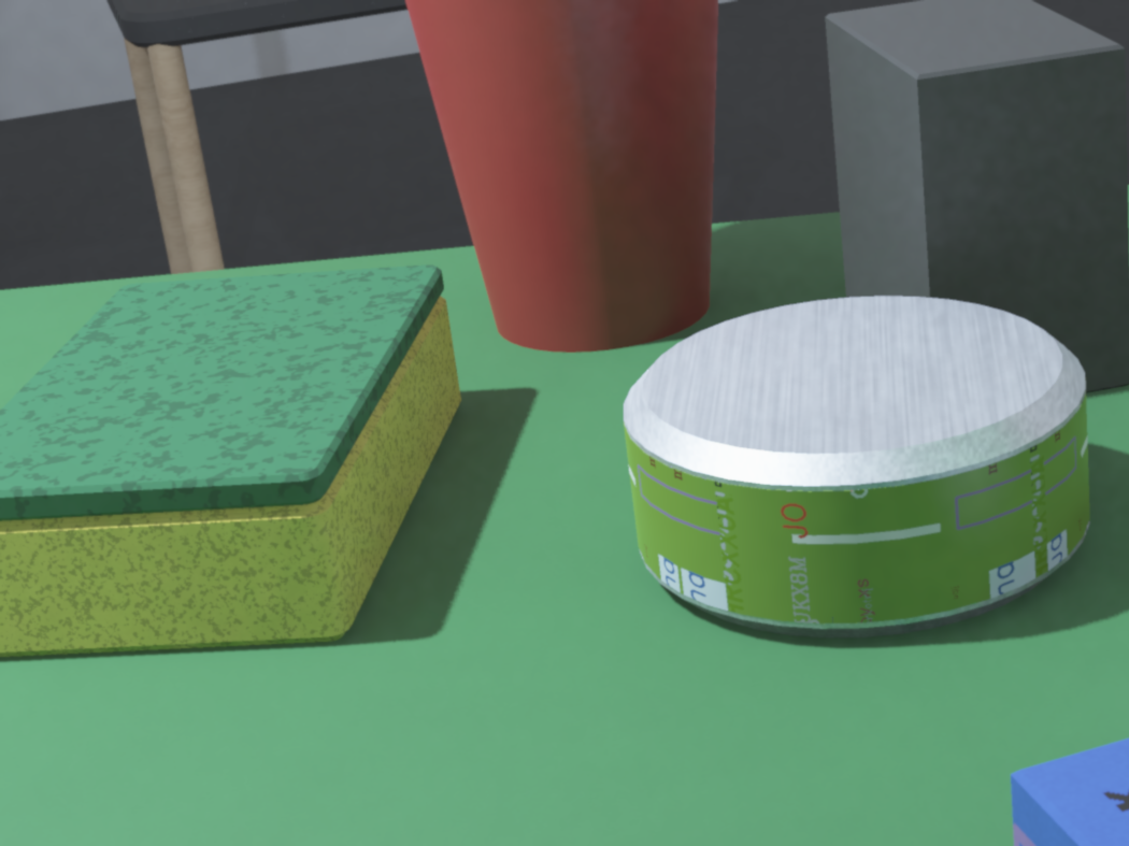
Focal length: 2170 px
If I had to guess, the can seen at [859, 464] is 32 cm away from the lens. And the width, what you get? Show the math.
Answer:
Depth ≈ 38.7 cm
Edge pixels: (630, 476), (1088, 458)
Apparent span = √((1088 − 630)² + (476 − 458)²) = 458 px
Actual span = depth × apparent span ÷ focal length = 38.7 × 458 ÷ 2170 = 8.2 cm
